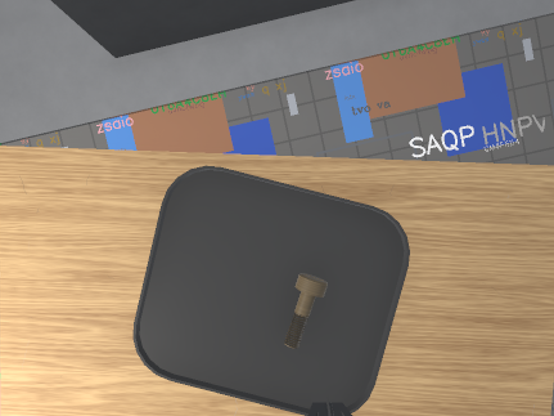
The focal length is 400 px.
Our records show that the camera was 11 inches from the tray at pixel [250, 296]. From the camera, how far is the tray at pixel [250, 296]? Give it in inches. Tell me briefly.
In camera coordinates, the tray at pixel [250, 296] has a depth of 11 inches.
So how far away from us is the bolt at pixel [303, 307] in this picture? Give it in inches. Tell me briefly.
The camera is separated from the bolt at pixel [303, 307] by 10.4 inches.
